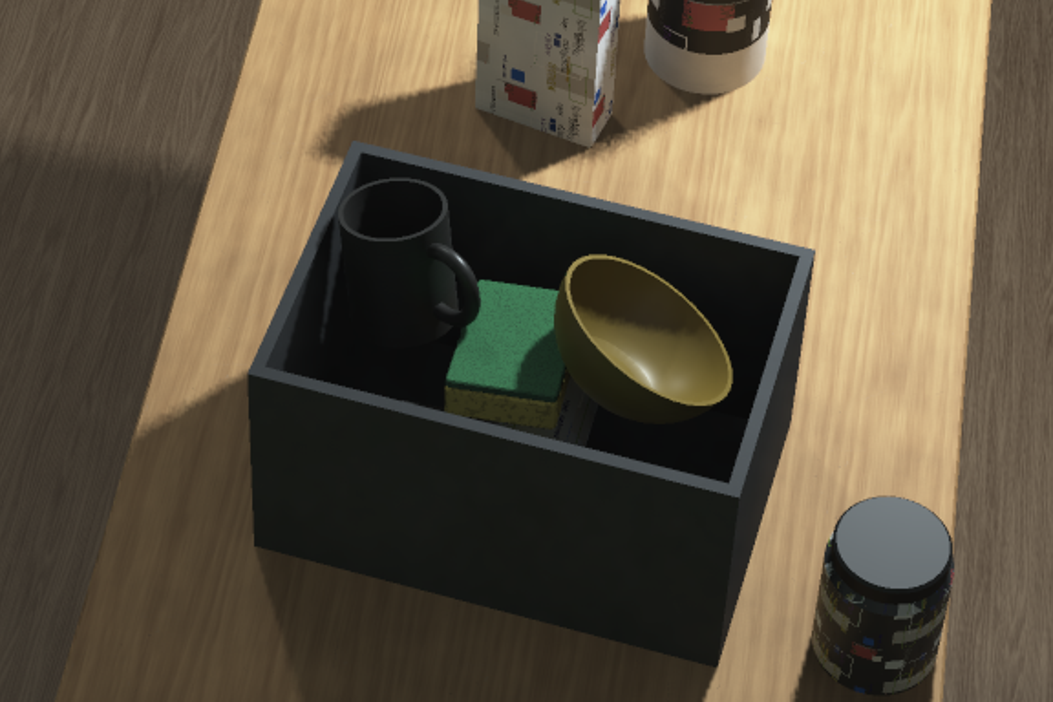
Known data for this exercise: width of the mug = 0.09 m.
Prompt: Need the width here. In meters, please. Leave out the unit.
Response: 0.09

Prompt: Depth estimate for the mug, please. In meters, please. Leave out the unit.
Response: 2.53

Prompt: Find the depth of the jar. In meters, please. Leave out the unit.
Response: 2.44

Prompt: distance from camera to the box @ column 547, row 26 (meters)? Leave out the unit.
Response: 2.85

